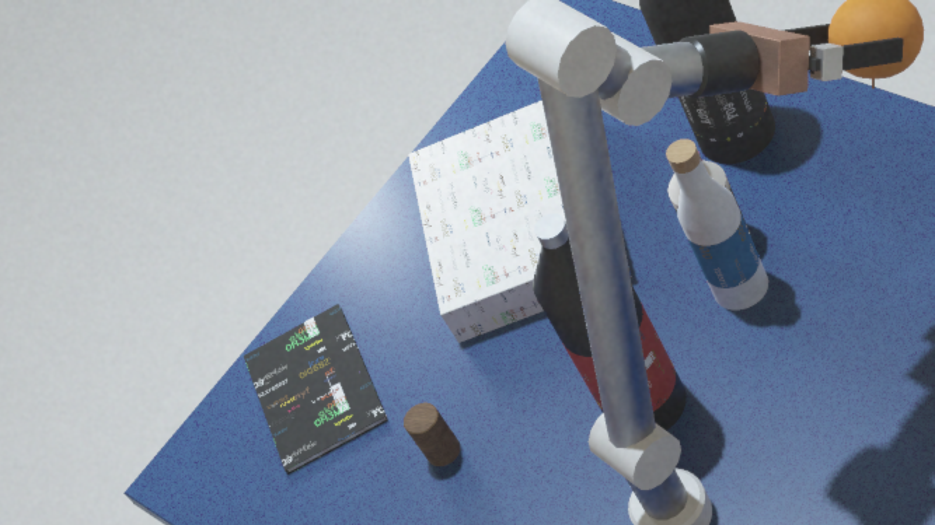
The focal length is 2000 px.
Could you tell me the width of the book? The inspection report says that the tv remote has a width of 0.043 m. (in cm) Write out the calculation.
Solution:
Distance from the camera ≈ 230.0 cm
Edge pixels: (264, 409), (365, 367)
Size in pixels = √((365 − 264)² + (409 − 367)²) = 109 px
Real size = distance from the camera × size in pixels ÷ focal length = 230.0 × 109 ÷ 2000 = 12.5 cm
